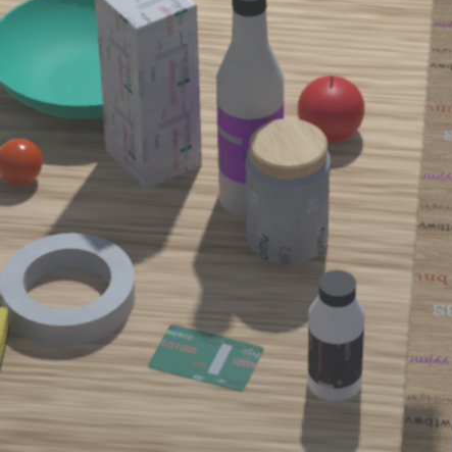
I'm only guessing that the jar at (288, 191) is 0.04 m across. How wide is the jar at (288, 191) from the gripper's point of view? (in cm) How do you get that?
Depth ≈ 171.5 cm
Opposite edges: (247, 191), (329, 191)
Span in the image = 329 − 247 = 82 px
Focal length ≈ 1980 px
True span = depth × span in the image / focal length = 171.5 × 82 / 1980 = 7.1 cm
